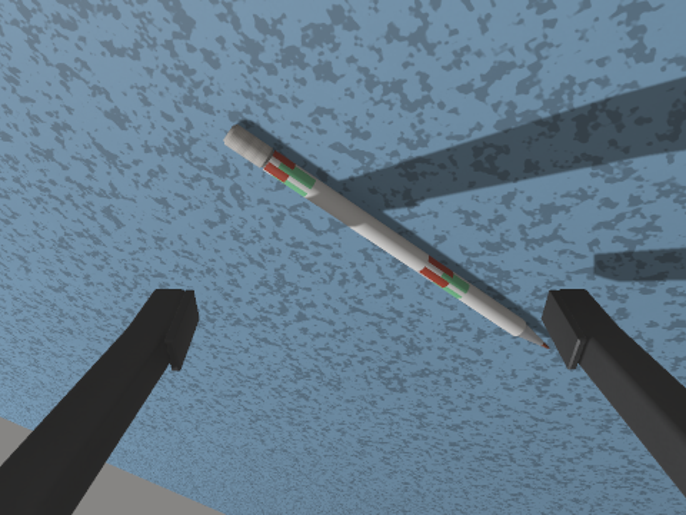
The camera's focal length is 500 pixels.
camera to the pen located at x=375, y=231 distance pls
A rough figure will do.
16 centimetres

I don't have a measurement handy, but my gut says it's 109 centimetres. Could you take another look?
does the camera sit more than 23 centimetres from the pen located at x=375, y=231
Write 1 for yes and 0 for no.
0

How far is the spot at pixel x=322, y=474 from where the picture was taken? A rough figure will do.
46 centimetres

